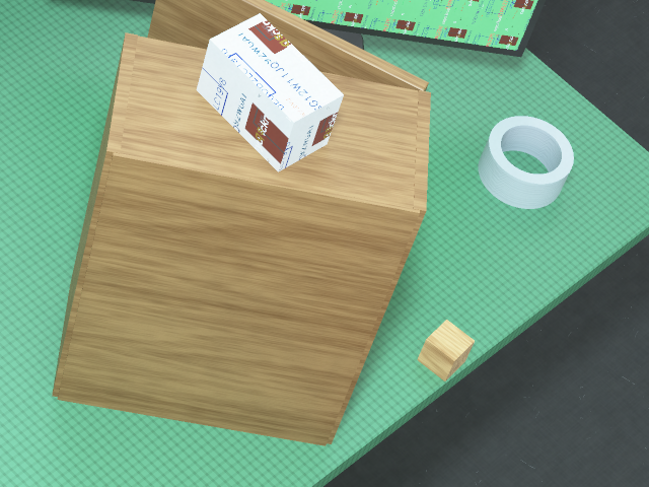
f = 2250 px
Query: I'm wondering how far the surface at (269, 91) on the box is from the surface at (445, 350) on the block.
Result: 53 centimetres
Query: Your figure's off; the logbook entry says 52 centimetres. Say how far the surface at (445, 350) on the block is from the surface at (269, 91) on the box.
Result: 52 centimetres
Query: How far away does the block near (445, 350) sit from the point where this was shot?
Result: 245 centimetres
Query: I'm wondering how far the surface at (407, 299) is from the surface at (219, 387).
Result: 31 centimetres
